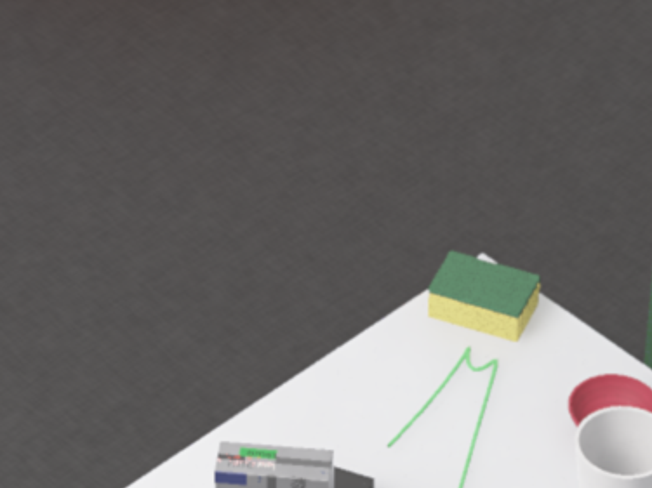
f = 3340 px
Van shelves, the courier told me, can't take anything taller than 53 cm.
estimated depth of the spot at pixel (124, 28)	453 cm
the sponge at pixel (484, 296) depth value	320 cm
